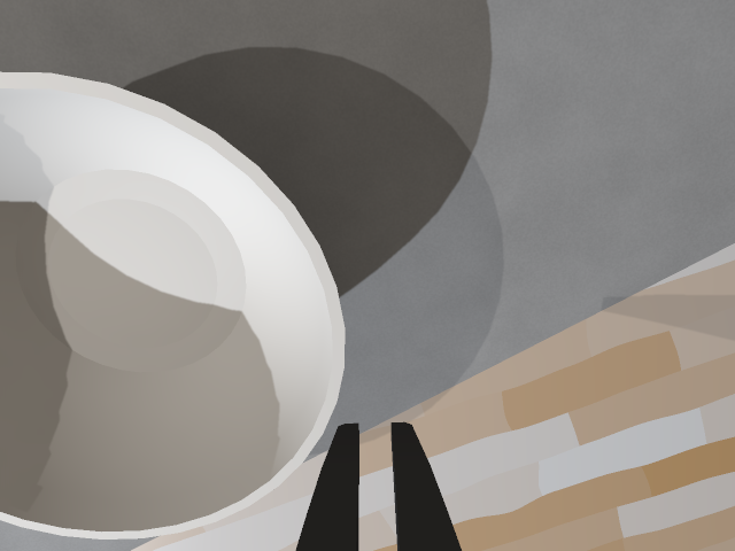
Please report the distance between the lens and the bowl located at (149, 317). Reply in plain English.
7 inches.
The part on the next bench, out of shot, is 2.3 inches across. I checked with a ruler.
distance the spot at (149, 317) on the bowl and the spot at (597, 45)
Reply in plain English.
Close to 5.9 inches.
